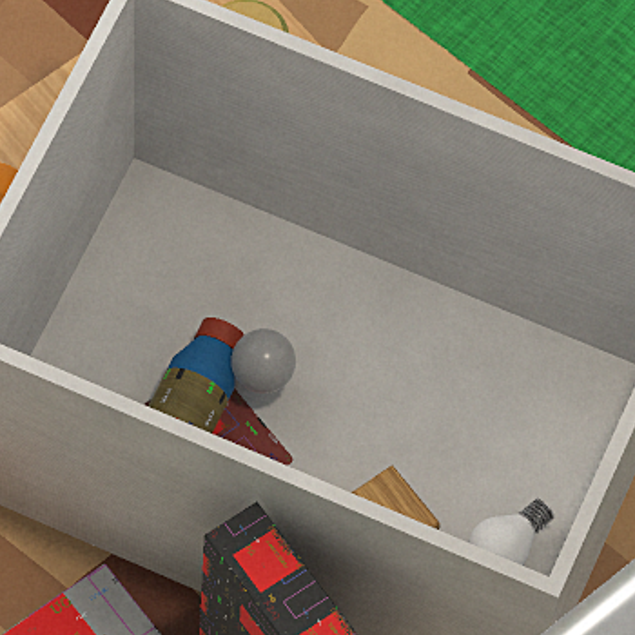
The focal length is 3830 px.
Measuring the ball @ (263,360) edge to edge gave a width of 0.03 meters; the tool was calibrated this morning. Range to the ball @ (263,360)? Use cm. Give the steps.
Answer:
Physical size ≈ 3.0 cm, as given
Edge pixels: (241, 338), (286, 383)
Size in pixels = √((286 - 241)² + (383 - 338)²) = 64 px
Distance = focal length × physical size / size in pixels = 3830 × 3.0 / 64 = 179.5 cm
